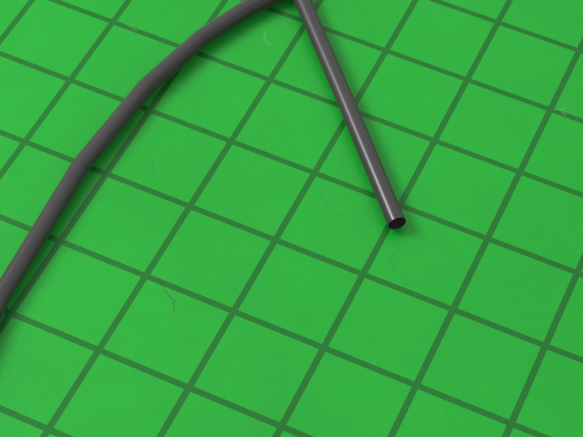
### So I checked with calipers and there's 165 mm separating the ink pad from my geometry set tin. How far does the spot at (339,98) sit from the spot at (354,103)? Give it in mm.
The spot at (354,103) and the spot at (339,98) are 5 mm apart.

